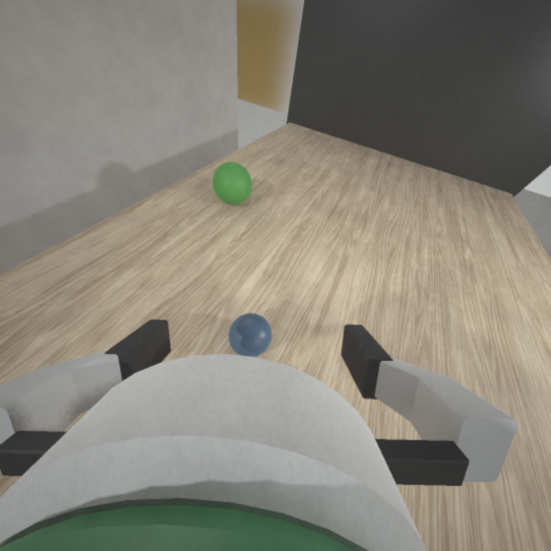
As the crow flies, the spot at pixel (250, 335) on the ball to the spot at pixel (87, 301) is 0.19 m.
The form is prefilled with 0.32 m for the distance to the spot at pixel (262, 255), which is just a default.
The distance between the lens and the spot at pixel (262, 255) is 0.3 m.
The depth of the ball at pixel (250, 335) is 0.18 m.
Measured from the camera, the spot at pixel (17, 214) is 0.37 m away.
